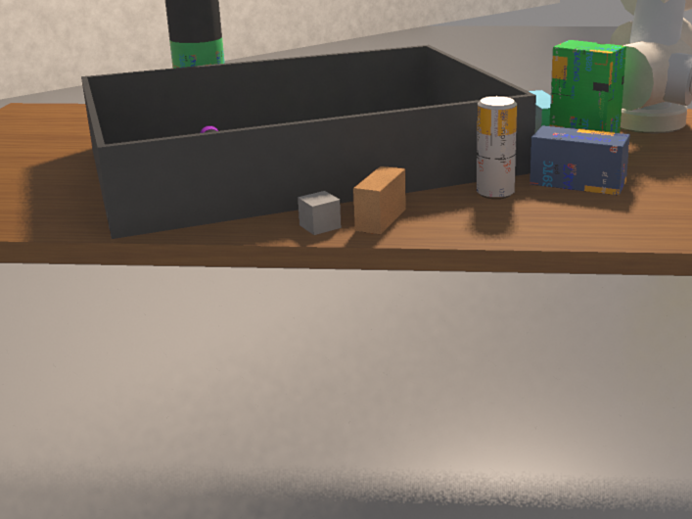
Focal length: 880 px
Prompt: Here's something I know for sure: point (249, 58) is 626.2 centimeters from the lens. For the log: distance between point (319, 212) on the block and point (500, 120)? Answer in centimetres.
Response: 34.2

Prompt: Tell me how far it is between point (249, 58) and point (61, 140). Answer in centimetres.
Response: 449.6

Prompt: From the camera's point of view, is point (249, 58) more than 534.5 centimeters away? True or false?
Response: True

